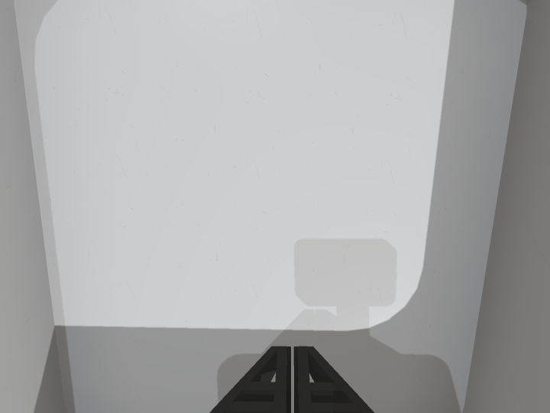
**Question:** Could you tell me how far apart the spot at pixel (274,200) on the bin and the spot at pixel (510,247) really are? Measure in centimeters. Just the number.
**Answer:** 10.9

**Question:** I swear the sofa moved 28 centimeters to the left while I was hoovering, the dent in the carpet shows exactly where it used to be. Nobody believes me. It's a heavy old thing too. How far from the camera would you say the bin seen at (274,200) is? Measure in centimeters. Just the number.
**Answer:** 20.9

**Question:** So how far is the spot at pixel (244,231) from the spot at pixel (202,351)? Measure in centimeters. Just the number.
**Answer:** 7.1

